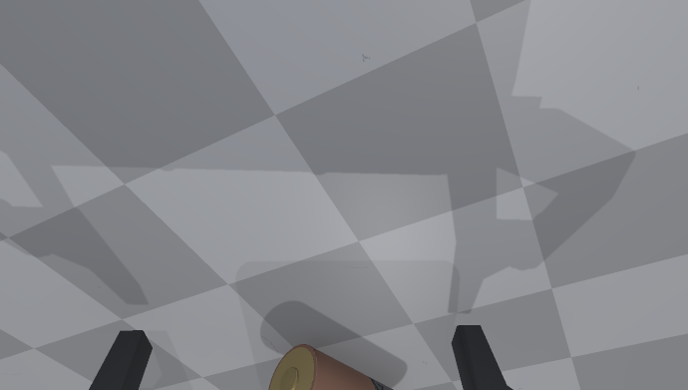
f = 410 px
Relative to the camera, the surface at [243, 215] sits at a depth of 111 mm.
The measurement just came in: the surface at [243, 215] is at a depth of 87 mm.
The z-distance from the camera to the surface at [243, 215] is 87 mm.
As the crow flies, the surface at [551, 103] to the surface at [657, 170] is 28 mm.
